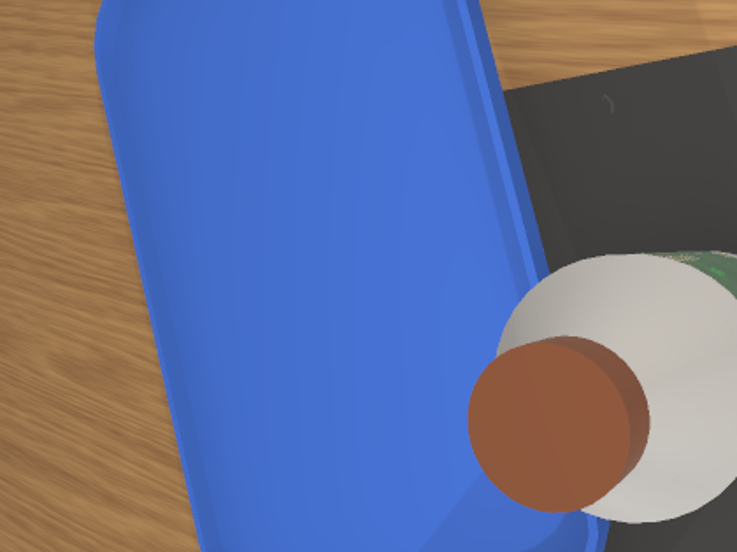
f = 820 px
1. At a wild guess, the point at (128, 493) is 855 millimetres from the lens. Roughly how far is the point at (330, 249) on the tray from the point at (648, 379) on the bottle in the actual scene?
about 205 millimetres
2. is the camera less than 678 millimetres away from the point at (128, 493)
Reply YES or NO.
YES
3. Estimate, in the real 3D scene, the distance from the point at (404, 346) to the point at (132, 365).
about 161 millimetres
